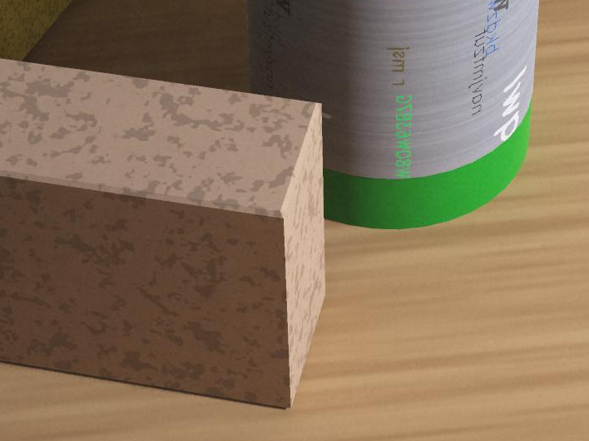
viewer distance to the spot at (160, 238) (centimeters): 41.7
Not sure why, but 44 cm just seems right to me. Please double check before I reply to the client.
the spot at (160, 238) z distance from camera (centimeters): 41.7
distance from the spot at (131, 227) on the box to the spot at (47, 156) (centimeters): 2
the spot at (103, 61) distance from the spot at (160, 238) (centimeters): 11
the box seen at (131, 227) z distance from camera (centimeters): 41.7
